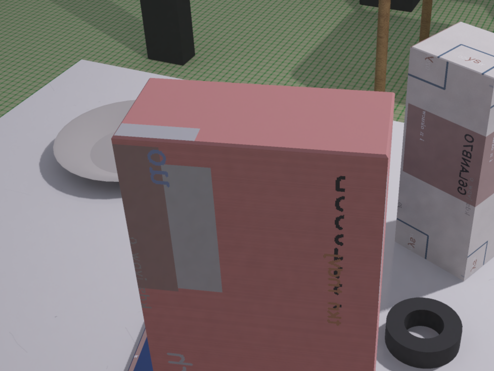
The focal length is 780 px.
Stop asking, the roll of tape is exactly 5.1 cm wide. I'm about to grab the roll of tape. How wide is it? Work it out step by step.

True size = 5.1 cm (your figure)
There's nothing to calculate: the width is 5.1 cm.
